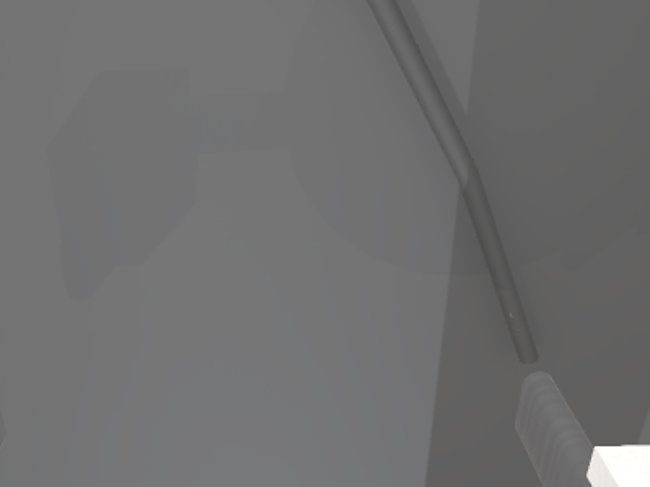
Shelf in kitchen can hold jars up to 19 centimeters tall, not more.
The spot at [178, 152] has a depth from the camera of 13.8 centimeters.
